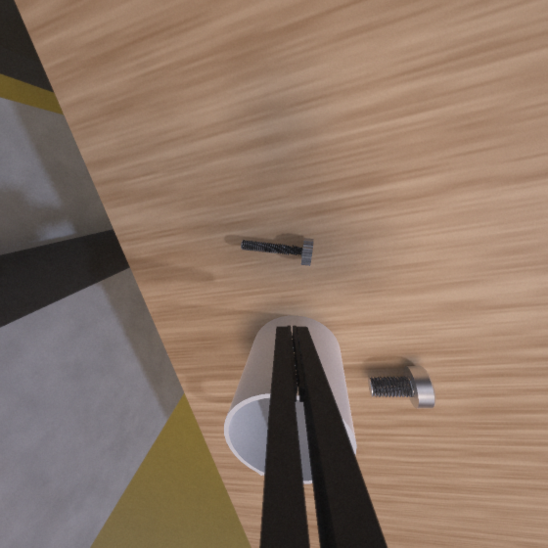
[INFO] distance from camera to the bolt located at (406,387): 7 inches
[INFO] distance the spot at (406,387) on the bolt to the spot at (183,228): 8 inches
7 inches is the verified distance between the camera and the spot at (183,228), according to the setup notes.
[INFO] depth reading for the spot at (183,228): 7 inches
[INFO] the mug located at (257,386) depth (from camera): 5 inches
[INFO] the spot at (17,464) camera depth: 13 inches
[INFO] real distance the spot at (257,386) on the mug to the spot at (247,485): 10 inches
